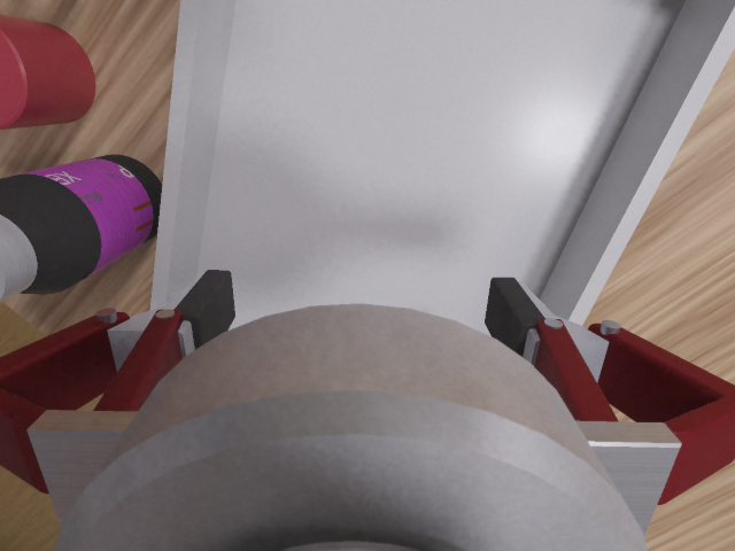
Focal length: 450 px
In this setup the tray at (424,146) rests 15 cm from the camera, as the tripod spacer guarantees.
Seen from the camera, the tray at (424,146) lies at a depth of 15 cm.
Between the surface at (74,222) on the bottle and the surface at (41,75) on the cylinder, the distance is 5 cm.
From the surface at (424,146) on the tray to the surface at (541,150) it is 4 cm.
